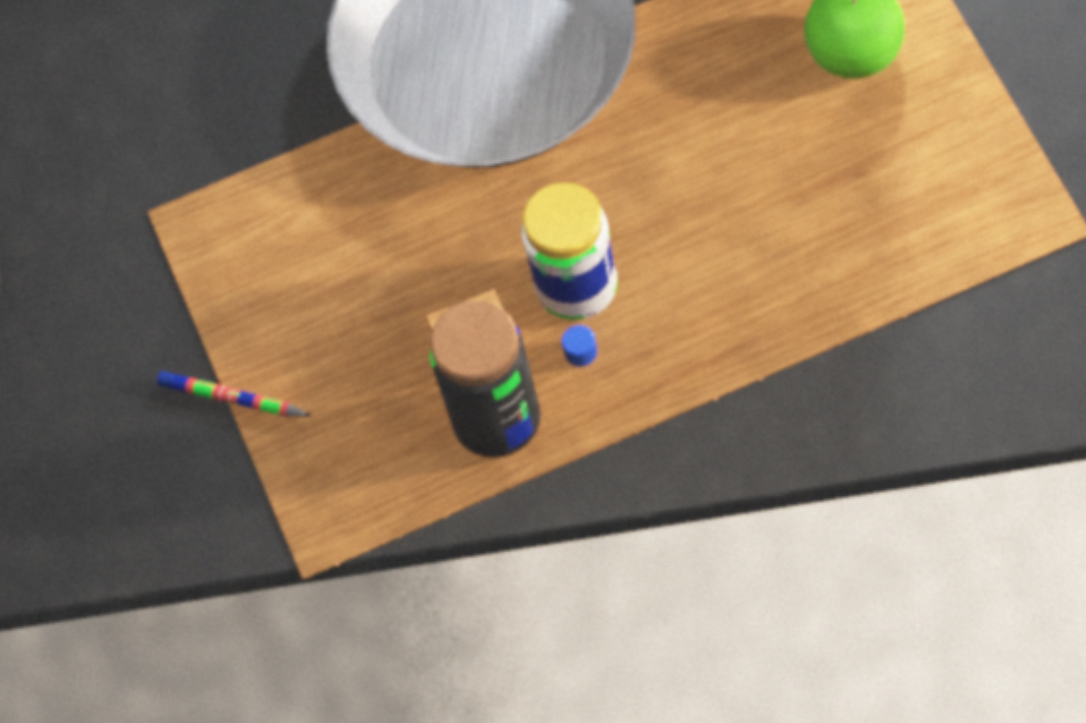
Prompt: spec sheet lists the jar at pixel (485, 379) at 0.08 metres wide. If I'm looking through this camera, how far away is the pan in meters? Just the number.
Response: 2.83

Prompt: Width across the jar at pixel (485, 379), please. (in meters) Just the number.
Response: 0.08

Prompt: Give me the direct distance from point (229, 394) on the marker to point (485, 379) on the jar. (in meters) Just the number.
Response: 0.32

